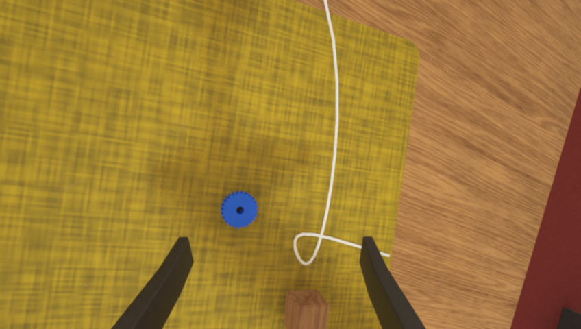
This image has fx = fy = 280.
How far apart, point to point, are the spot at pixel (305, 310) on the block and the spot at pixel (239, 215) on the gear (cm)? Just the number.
11.1
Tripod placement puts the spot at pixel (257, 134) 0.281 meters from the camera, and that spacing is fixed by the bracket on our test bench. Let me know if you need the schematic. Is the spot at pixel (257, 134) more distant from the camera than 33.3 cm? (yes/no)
No
